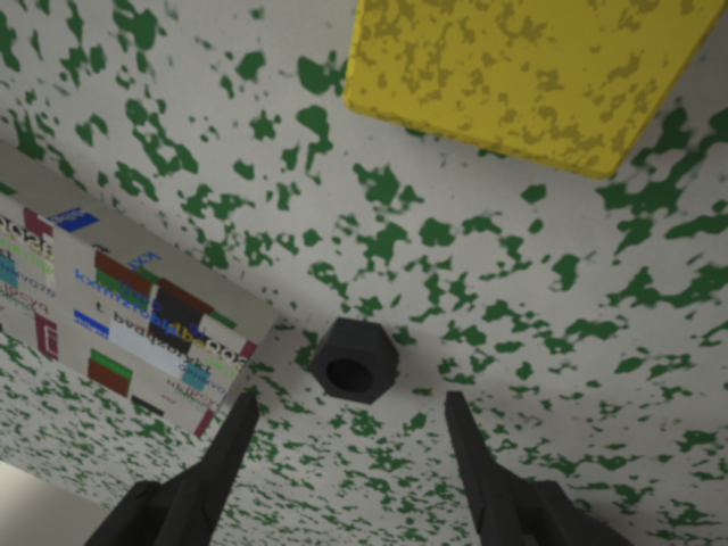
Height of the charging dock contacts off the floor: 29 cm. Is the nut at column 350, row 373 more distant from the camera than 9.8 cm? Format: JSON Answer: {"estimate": true}
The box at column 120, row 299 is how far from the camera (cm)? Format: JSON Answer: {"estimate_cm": 12.5}
